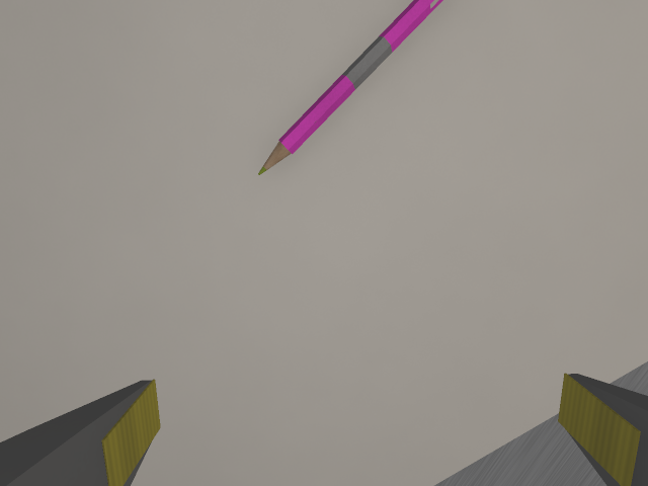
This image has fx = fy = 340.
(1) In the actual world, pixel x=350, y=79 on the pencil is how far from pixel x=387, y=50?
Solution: approx. 0.018 m
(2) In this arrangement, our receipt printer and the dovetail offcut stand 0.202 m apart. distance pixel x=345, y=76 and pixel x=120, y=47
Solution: approx. 0.09 m
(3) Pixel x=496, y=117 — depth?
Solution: approx. 0.142 m
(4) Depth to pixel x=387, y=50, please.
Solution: approx. 0.129 m
